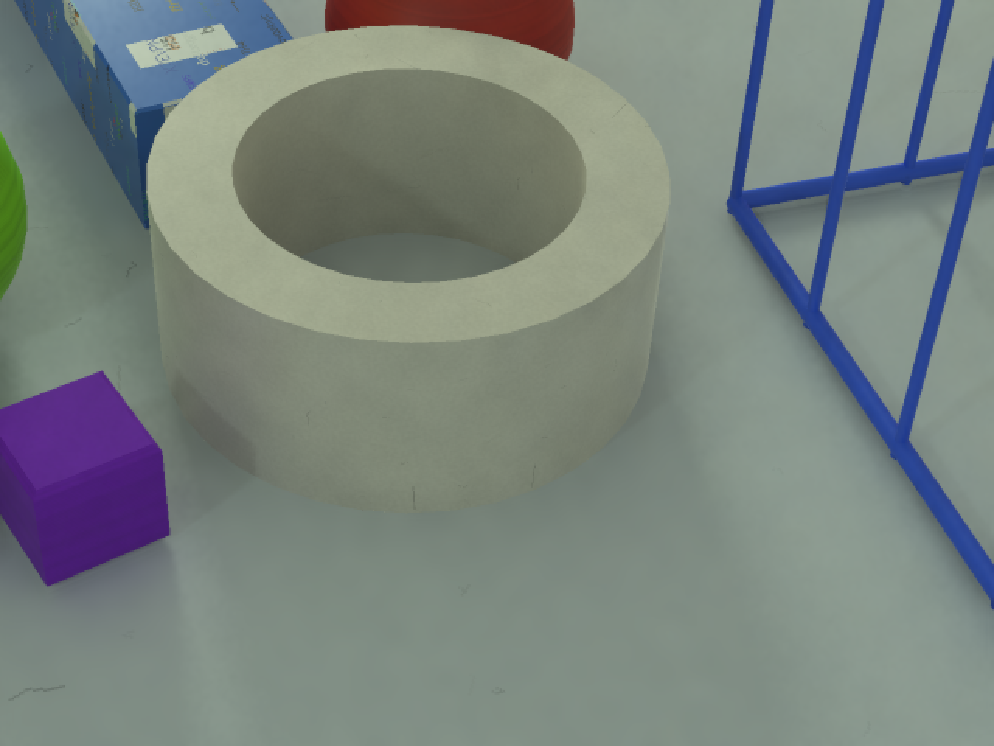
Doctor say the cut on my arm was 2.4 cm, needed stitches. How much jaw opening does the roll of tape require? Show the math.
Distance from the camera: about 41.0 cm
Endpoints: (154, 268), (660, 268)
Size in pixels = 660 - 154 = 506 px
Focal length: about 1950 px
Actual size = distance from the camera * size in pixels / focal length = 41.0 * 506 / 1950 = 10.6 cm
